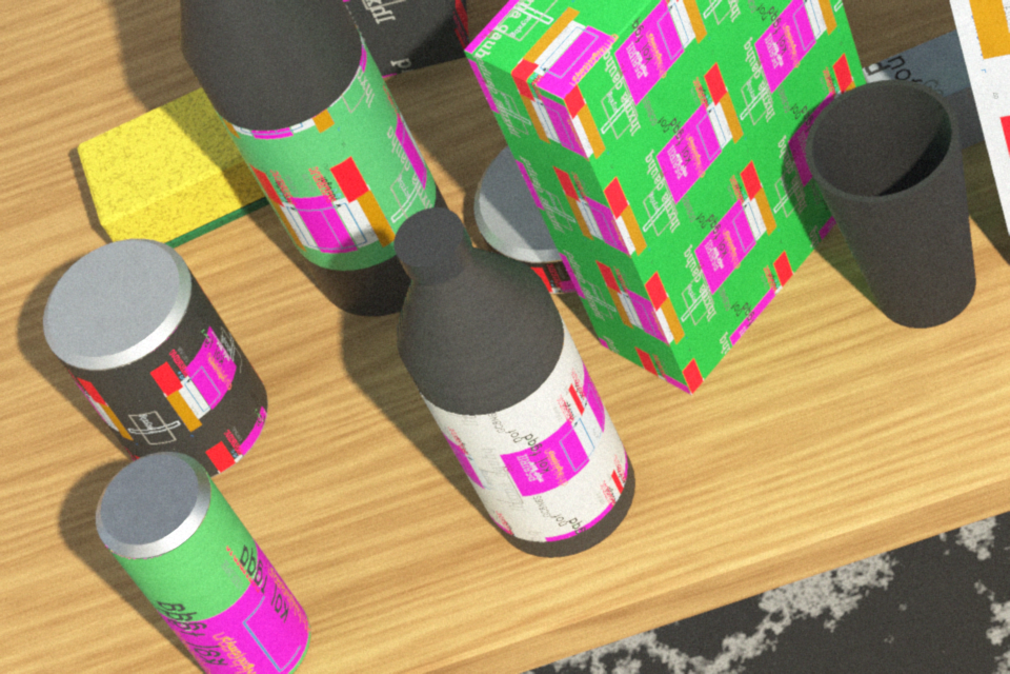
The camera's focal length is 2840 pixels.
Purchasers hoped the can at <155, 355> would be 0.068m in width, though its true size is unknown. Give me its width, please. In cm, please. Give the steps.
Depth: about 133.6 cm
Edge pixels: (93, 404), (221, 319)
Size in pixels = sqrt((221 - 93)^2 + (404 - 319)^2) = 154 px
Actual size = depth * size in pixels / focal length = 133.6 * 154 / 2840 = 7.2 cm
